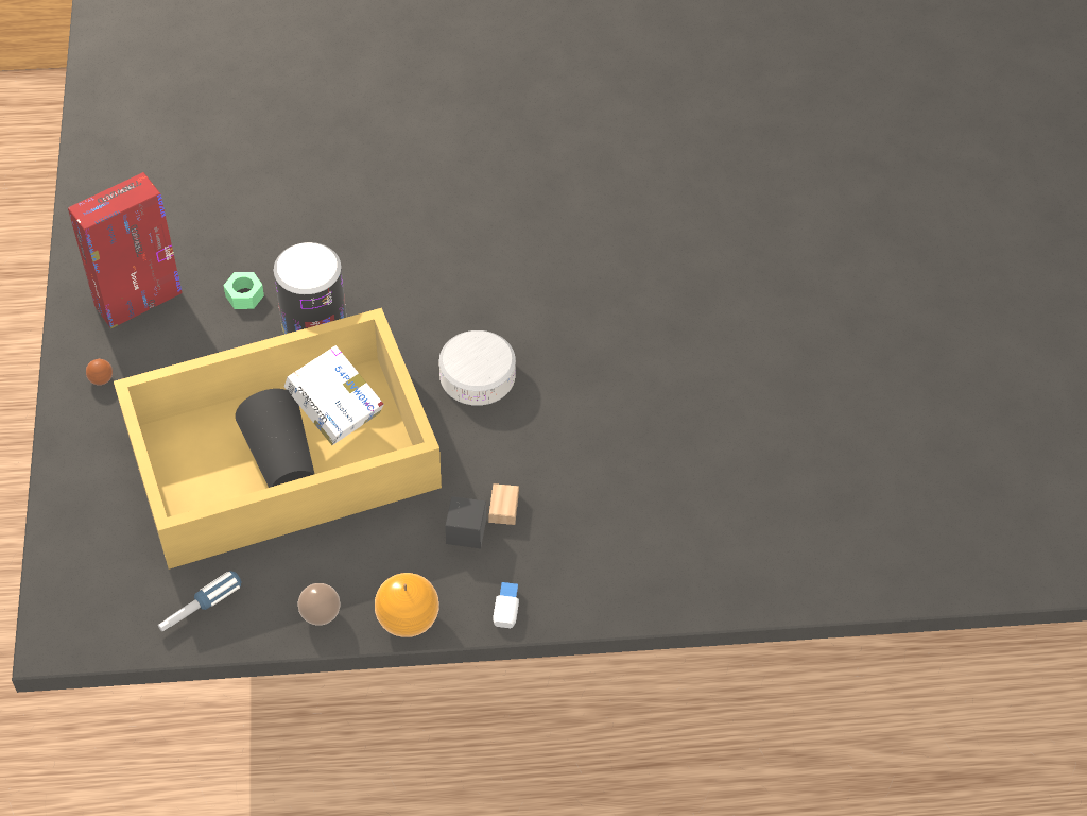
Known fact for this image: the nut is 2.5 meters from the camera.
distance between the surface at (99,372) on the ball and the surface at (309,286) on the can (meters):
0.3
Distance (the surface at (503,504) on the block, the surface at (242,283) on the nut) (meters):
0.5
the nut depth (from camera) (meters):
2.5
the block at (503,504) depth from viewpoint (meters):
2.3
